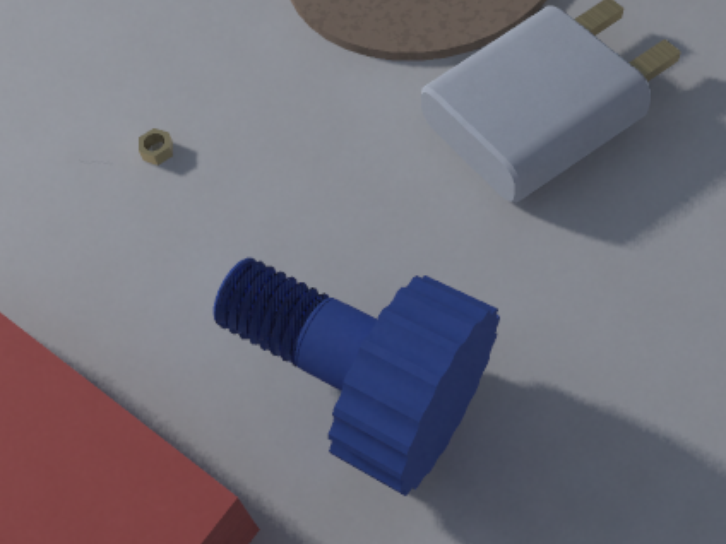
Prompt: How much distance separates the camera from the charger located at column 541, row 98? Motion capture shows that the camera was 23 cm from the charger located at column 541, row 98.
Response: 23 cm

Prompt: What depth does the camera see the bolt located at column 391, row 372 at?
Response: 17.7 cm

